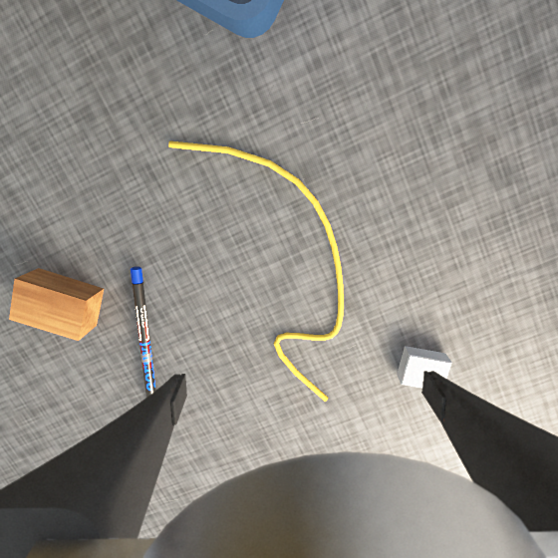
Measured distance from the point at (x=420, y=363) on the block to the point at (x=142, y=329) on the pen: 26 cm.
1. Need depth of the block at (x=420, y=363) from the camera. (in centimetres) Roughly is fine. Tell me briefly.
39 cm.
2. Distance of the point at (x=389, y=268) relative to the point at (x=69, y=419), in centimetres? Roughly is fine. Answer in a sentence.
I get 36 cm.
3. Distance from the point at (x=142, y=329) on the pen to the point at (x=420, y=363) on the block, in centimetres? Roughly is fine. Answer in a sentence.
The answer is 26 cm.
